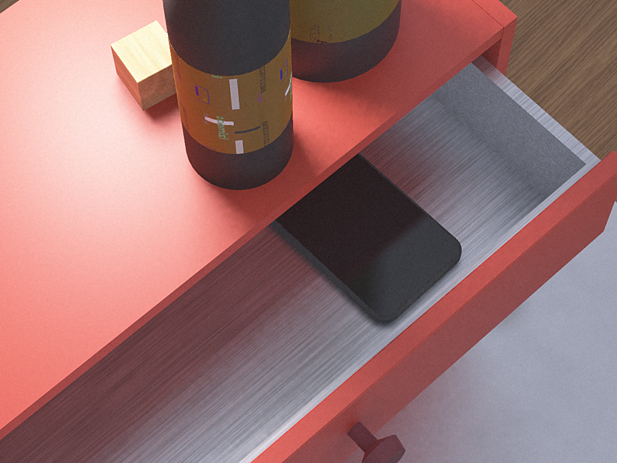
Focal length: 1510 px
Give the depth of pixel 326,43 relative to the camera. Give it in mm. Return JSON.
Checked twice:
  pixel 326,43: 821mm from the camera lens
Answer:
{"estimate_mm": 821}
